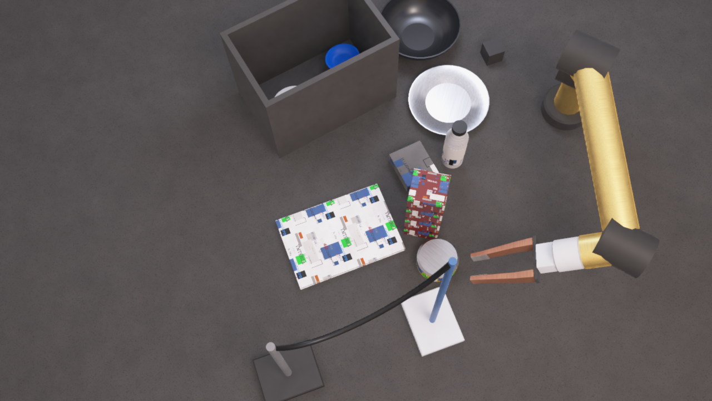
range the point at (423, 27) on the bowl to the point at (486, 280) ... 0.67 m
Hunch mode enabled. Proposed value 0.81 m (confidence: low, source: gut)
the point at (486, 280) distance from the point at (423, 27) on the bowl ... 0.67 m
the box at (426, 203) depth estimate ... 1.3 m
